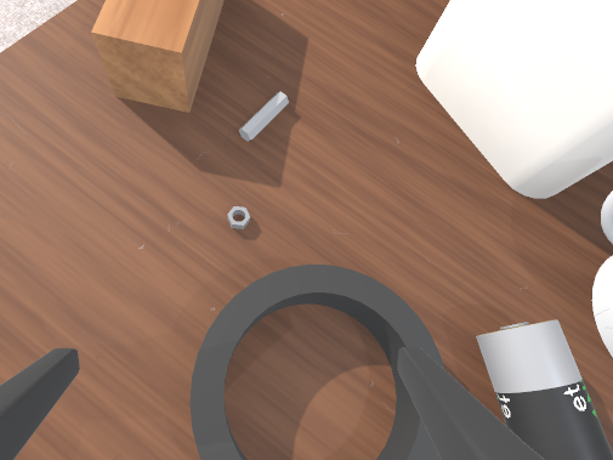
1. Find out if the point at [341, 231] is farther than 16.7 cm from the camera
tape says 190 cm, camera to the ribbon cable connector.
Yes
